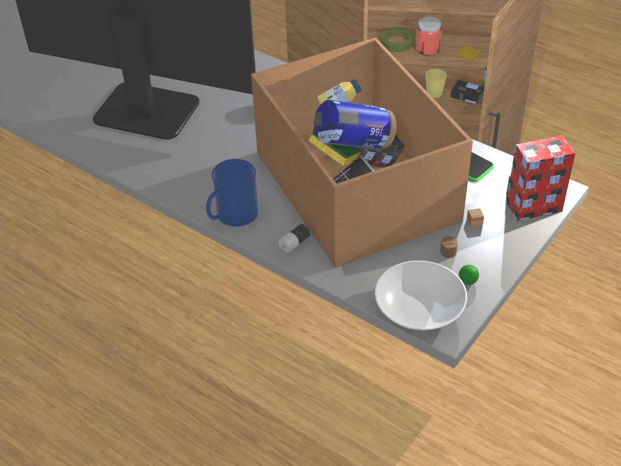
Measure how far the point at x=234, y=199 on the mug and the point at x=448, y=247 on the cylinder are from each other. 0.45 m
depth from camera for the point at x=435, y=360 2.81 m
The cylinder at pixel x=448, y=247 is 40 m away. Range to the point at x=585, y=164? 3.4 m
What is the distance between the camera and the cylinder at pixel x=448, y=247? 40 m can't be right. It looks like about 1.95 m.
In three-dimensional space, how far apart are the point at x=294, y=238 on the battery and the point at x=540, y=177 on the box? 0.51 m
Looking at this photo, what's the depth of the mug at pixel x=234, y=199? 1.99 m
